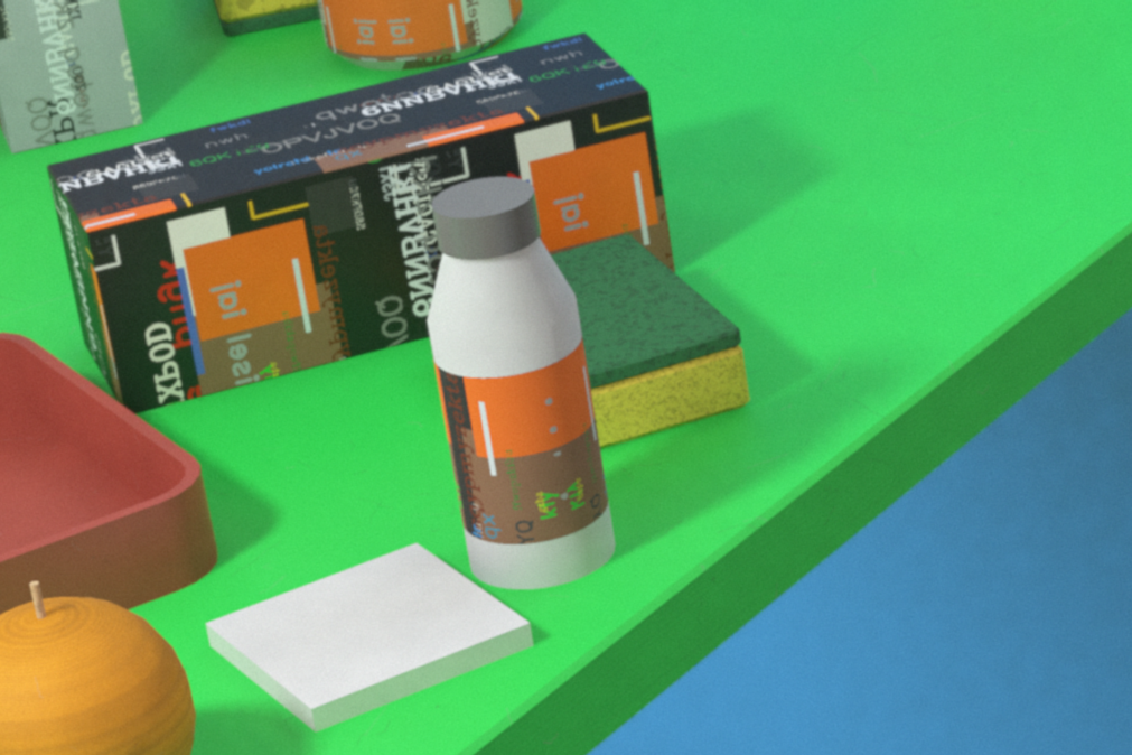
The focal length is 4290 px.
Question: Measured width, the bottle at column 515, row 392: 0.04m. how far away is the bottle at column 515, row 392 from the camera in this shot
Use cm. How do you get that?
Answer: True size ≈ 4.0 cm, as given
Edges: (441, 395), (586, 370)
Size in pixels = √((586 − 441)² + (395 − 370)²) = 147 px
Distance = focal length × true size ÷ size in pixels = 4290 × 4.0 ÷ 147 = 116.7 cm
